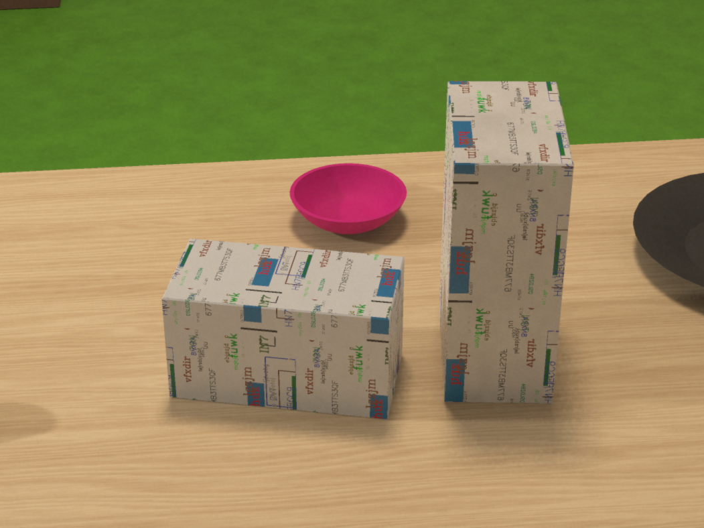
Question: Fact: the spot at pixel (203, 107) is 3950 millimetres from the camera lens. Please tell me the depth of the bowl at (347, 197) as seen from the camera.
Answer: around 1411 millimetres

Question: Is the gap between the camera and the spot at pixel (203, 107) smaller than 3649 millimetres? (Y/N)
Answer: N

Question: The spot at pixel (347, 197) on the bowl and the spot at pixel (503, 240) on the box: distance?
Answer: around 346 millimetres

